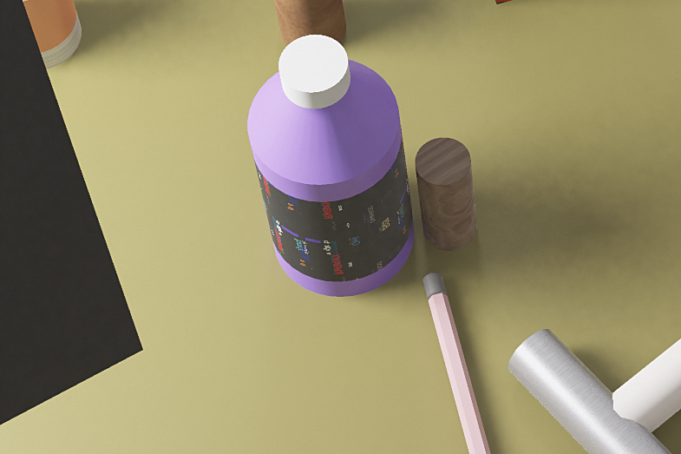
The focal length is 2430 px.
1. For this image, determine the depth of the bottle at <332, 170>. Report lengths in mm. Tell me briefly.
The depth of the bottle at <332, 170> is 1069 millimetres.
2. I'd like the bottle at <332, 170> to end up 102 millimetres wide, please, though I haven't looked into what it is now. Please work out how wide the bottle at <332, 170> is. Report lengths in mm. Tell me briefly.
The span of the bottle at <332, 170> from edge to edge is 66 millimetres.
